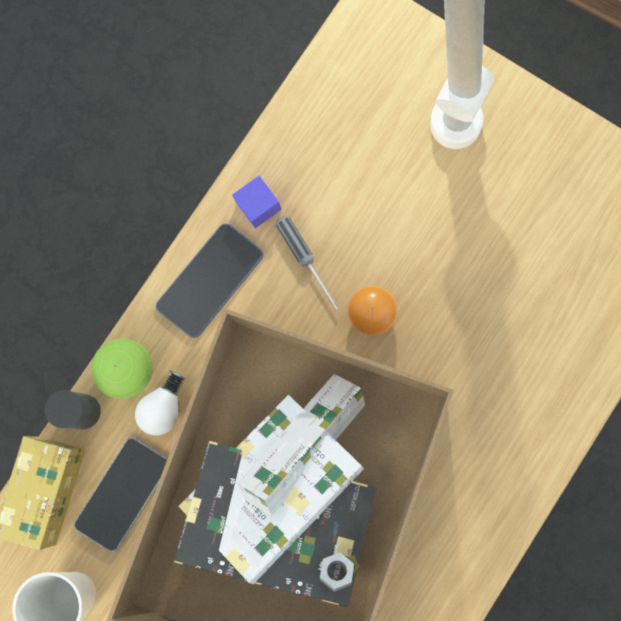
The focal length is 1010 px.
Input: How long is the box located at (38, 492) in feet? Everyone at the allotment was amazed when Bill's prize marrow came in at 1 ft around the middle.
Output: 0.4 ft
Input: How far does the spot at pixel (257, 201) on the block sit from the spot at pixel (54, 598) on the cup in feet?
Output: 1.9 ft
